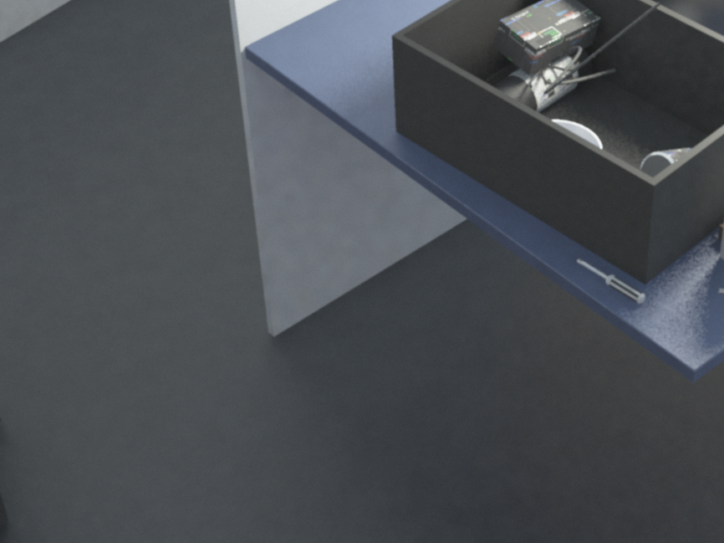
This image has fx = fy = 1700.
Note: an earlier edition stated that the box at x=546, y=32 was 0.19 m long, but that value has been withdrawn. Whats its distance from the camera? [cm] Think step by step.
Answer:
True size ≈ 19.0 cm
Edge pixels: (502, 53), (589, 10)
Size in the image = sqrt((589 - 502)^2 + (53 - 10)^2) = 97 px
Distance from the camera = focal length * true size / size in the image = 1700 * 19.0 / 97 = 333.0 cm
